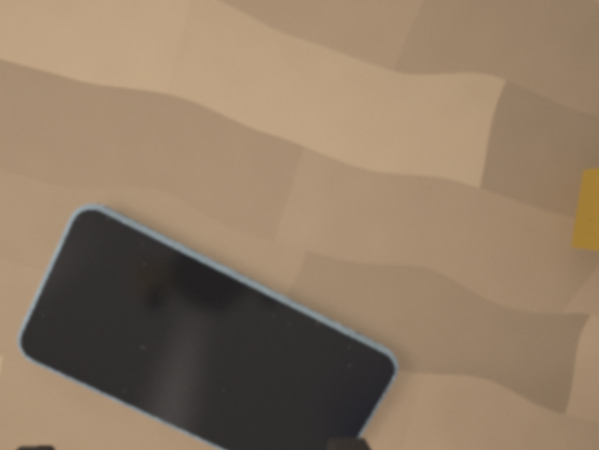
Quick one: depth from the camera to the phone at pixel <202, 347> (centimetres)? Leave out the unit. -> 19
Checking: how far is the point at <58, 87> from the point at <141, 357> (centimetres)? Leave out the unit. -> 11
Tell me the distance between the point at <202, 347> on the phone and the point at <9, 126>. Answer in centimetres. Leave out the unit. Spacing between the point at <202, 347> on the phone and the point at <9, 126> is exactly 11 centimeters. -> 11
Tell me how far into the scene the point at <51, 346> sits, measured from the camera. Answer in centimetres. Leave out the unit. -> 17
